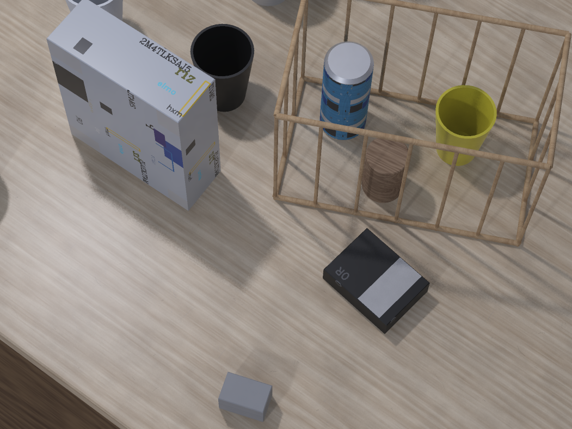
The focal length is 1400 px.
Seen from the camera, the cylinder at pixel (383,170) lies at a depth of 1.5 m.
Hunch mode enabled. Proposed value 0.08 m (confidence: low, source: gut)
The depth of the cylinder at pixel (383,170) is 1.5 m.
